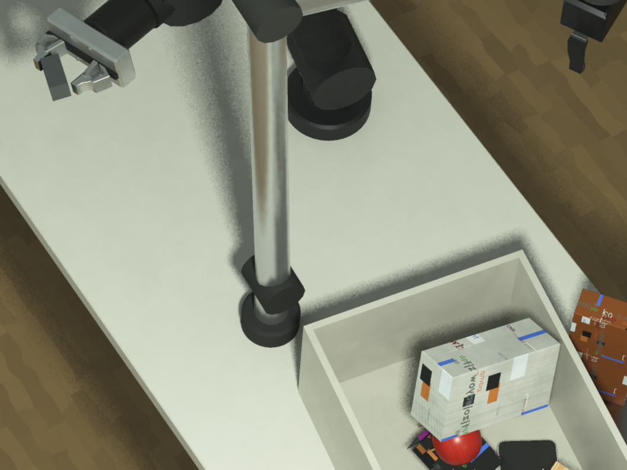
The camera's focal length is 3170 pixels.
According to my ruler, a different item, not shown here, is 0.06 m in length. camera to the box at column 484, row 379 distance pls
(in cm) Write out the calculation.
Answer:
True size ≈ 18.8 cm
Edge pixels: (413, 402), (557, 354)
Size in the image = √((557 - 413)² + (402 - 354)²) = 152 px
Distance = focal length · true size / size in the image = 3170 · 18.8 / 152 = 392.1 cm
